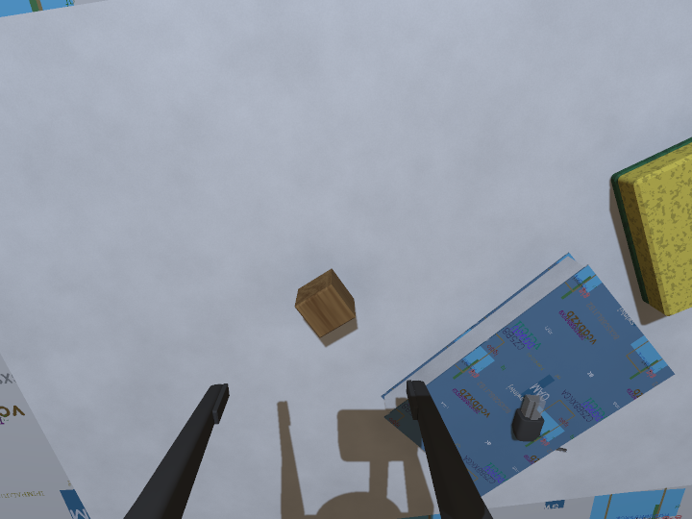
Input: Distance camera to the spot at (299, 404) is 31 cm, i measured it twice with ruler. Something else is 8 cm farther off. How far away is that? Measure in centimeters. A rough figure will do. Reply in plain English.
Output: That would be 39 cm.
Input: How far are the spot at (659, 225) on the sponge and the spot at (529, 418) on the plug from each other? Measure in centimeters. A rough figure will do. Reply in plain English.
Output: Measured in 3D, the distance from the spot at (659, 225) on the sponge to the spot at (529, 418) on the plug is 15 cm.
